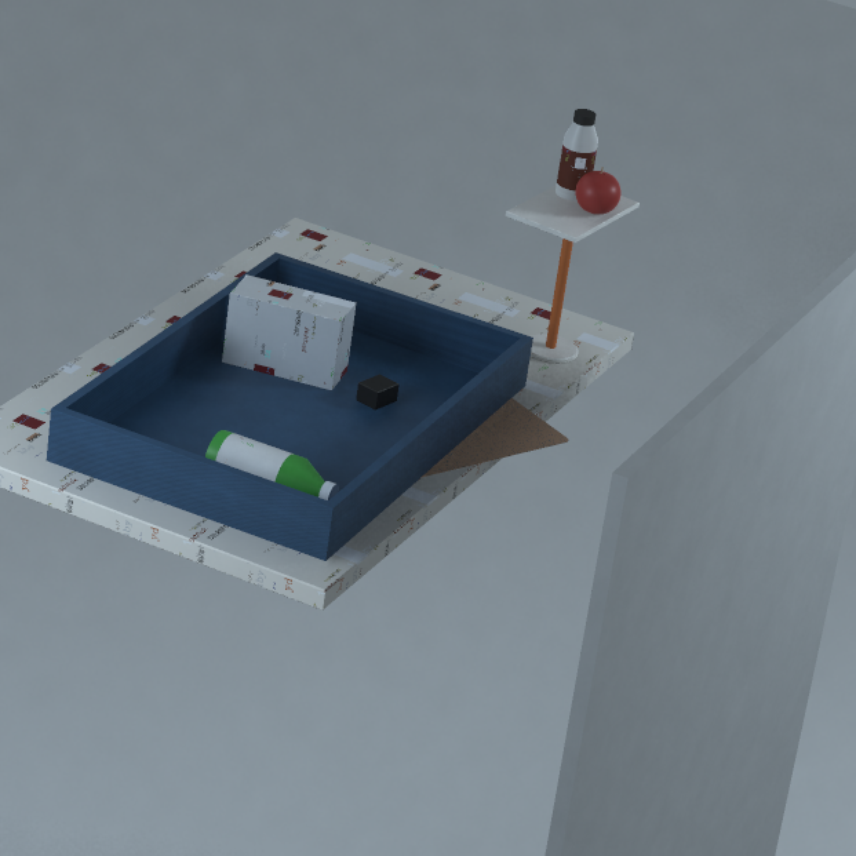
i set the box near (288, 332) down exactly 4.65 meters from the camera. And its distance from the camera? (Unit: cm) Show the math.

Distance from the camera ≈ 465.0 cm, as given
There's nothing to calculate: the depth is 465.0 cm.
